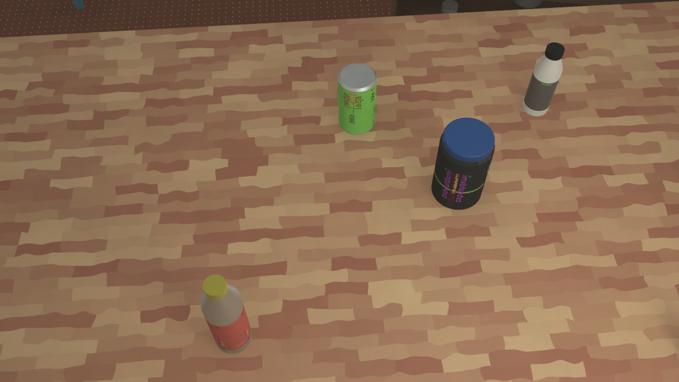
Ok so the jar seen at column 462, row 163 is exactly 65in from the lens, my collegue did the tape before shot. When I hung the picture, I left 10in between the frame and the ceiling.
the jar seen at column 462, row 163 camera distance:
65in.
